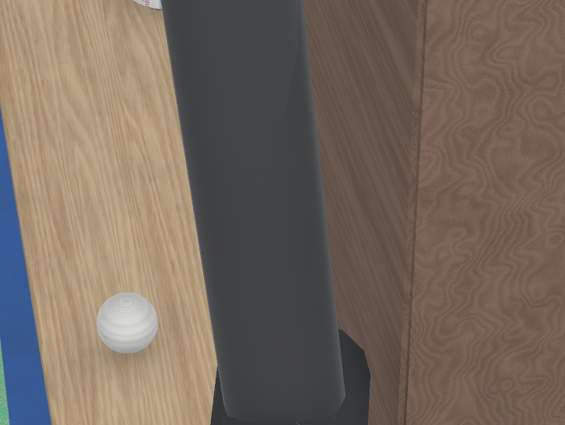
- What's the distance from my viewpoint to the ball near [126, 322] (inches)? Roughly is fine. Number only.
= 61
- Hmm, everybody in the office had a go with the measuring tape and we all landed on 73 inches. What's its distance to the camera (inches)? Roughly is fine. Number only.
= 73
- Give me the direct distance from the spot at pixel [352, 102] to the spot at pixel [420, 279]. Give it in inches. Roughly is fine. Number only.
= 5
